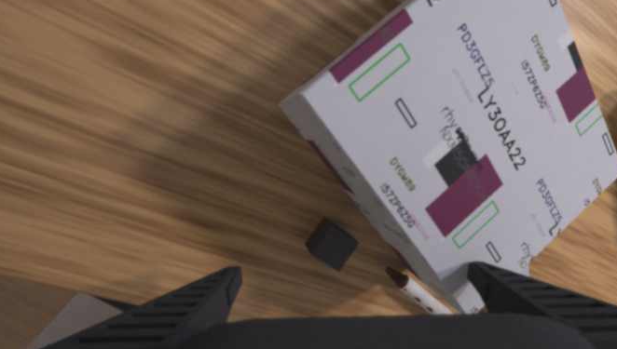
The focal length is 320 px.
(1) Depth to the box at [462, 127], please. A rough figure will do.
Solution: Estimated at 12 cm.
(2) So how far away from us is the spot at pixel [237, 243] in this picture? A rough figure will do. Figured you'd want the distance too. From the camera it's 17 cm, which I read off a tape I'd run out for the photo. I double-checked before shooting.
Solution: No need to estimate: it's 17 cm.
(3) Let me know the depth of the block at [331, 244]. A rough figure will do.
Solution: The camera is 16 cm from the block at [331, 244].
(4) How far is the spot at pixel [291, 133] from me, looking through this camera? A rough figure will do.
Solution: It's 17 cm away.
